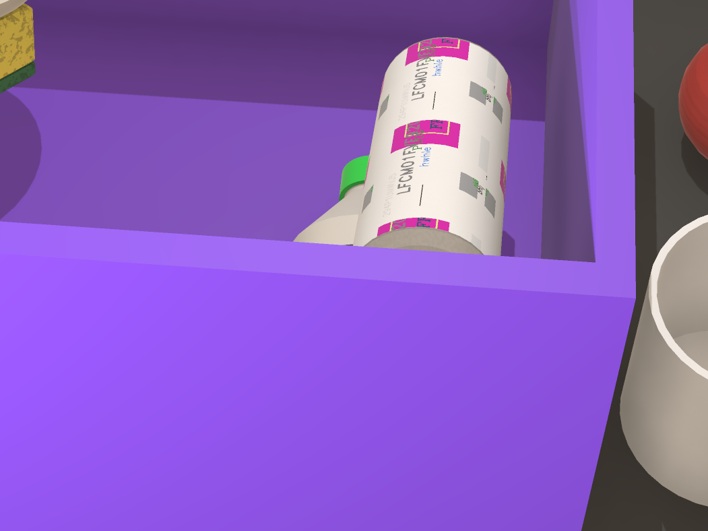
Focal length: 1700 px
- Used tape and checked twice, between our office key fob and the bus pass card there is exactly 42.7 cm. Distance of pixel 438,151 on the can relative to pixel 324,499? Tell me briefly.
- Roughly 13.5 cm in a straight line.
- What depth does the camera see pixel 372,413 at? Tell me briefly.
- Roughly 51.9 cm from the viewpoint.
